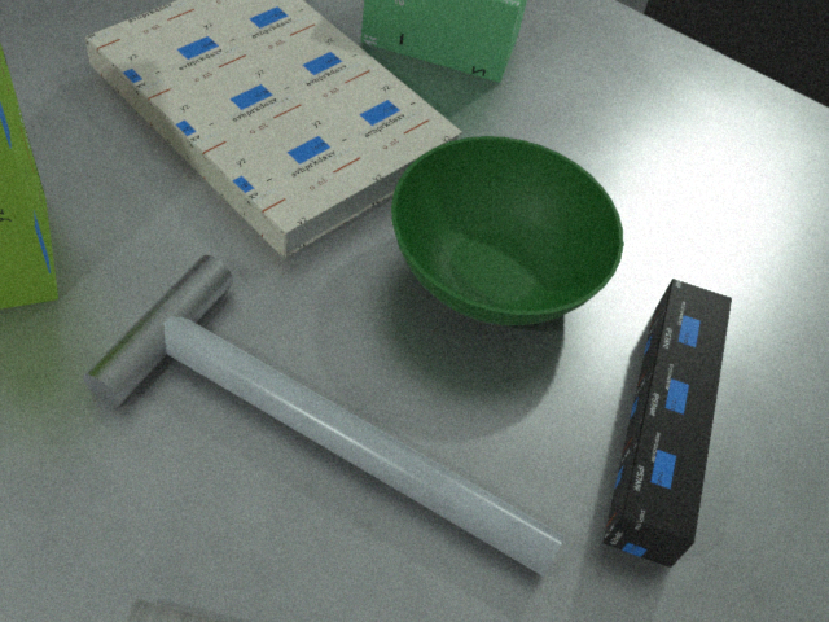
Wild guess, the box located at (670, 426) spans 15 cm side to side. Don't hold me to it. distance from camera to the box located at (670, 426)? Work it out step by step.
Physical size ~ 4.9 cm
Opposite edges: (631, 413), (710, 431)
Apparent size = sqrt((710 - 631)**2 + (431 - 413)**2) = 81 px
Focal length ~ 930 px
Depth = focal length * physical size / apparent size = 930 * 4.9 / 81 = 56.3 cm
